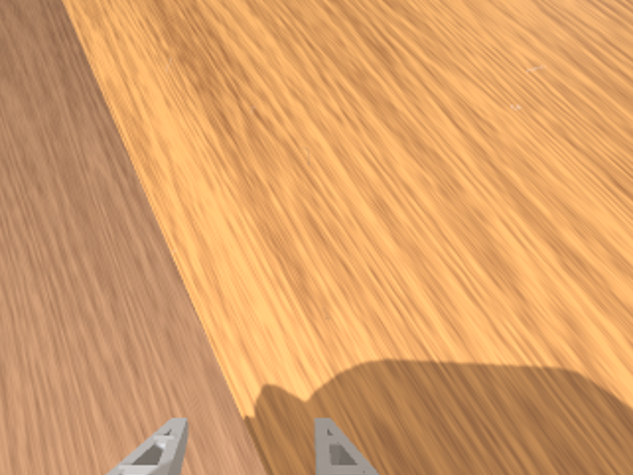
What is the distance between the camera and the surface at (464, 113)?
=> About 20.5 centimetres.
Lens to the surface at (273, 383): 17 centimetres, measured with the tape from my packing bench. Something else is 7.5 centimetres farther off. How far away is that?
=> It works out to 24.5 centimetres.
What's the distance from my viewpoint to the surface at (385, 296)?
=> Depth: 17.7 centimetres.
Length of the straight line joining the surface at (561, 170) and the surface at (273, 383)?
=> 11.2 centimetres
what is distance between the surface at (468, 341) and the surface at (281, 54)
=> It comes to 13.6 centimetres.
